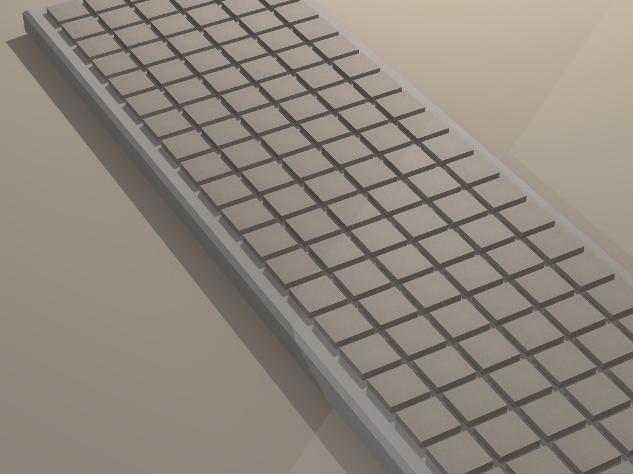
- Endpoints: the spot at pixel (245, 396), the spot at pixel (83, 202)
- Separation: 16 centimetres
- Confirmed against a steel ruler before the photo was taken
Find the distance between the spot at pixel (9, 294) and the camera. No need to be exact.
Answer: 68 centimetres
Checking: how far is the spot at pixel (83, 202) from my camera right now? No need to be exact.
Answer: 73 centimetres
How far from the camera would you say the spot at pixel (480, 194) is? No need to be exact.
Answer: 70 centimetres
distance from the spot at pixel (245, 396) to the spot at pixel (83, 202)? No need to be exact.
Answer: 16 centimetres
